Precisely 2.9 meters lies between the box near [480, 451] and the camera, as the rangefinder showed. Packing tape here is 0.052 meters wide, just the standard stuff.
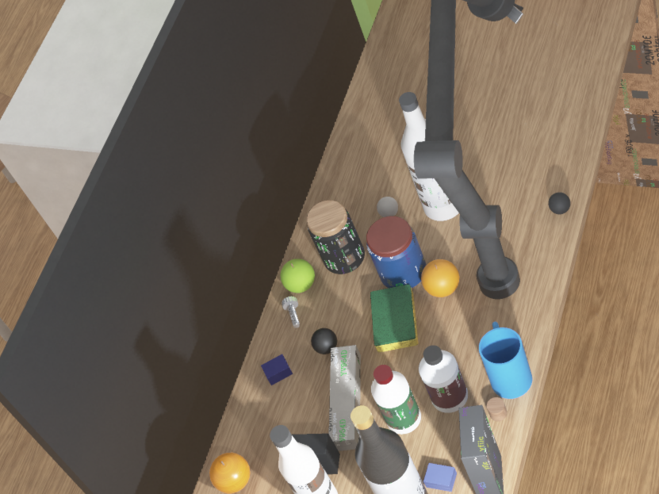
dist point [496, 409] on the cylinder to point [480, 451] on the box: 0.3 meters
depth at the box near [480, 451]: 2.9 meters
